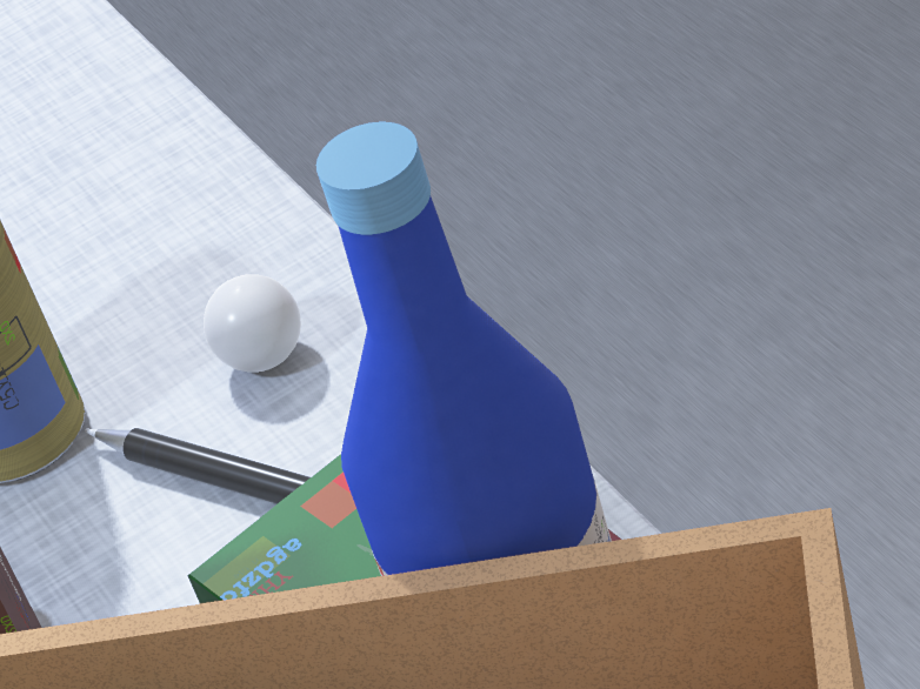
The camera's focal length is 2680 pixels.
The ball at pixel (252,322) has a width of 42 millimeters.
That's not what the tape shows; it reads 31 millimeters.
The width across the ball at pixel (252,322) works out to 31 millimeters.
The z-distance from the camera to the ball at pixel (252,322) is 855 millimeters.
